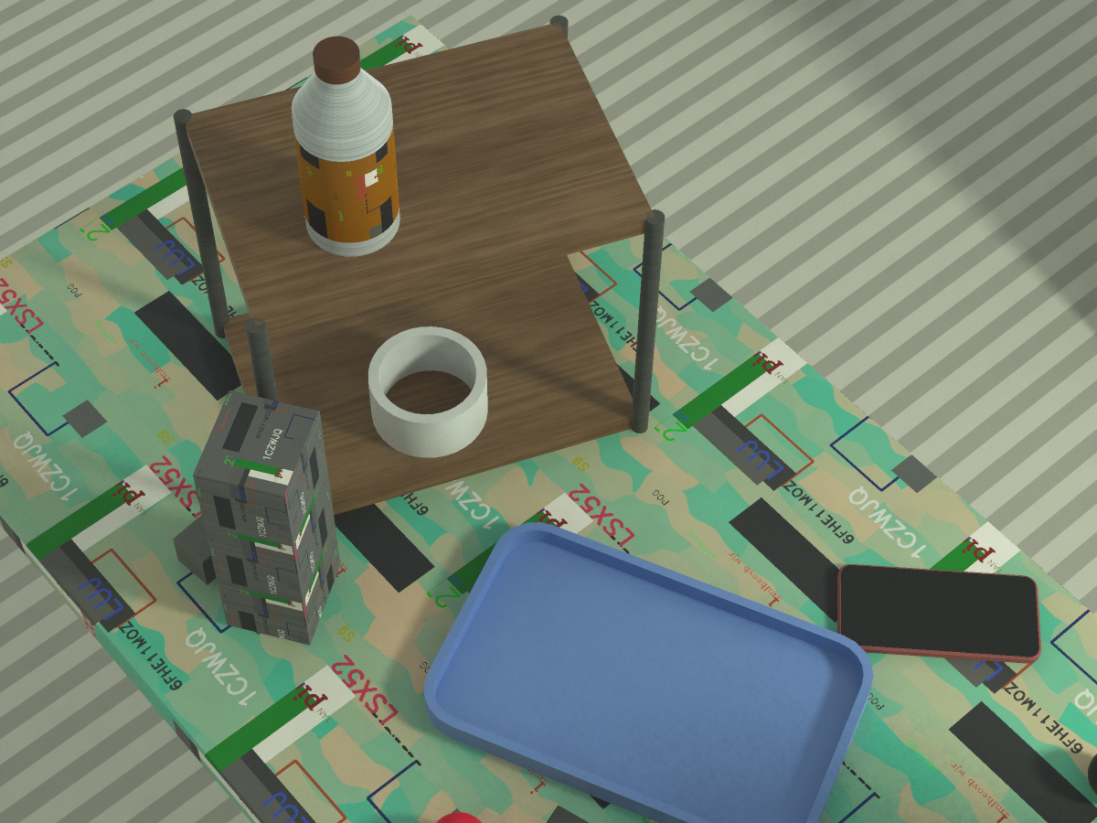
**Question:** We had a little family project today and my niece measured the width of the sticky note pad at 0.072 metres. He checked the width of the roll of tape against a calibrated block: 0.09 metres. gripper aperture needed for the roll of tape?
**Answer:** 0.09 metres.

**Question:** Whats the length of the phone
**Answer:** 0.15 metres.

